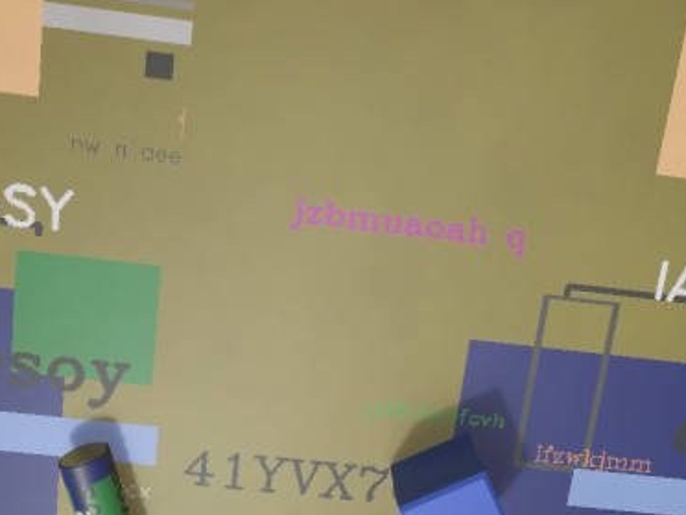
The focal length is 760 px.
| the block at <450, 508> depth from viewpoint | 20.4 cm |
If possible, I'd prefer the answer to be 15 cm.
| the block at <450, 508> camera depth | 20.4 cm |
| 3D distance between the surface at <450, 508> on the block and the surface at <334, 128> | 10.6 cm |
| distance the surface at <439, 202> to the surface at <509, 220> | 2.1 cm |
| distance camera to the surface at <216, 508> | 23 cm |
